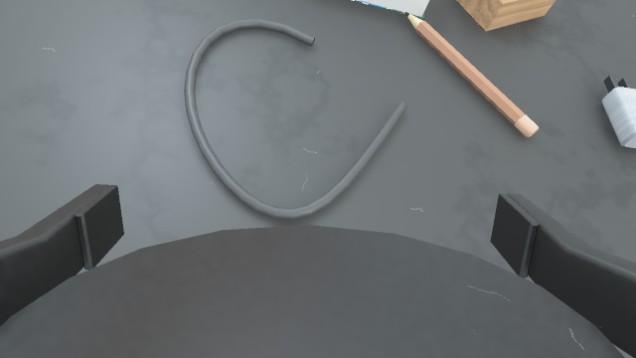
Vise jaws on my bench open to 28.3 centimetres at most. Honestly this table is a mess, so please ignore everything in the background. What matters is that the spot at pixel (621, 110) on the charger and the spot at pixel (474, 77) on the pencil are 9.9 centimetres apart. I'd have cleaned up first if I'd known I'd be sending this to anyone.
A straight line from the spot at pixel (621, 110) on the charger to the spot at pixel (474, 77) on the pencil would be 9.9 centimetres long.
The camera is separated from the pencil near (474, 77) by 28.2 centimetres.
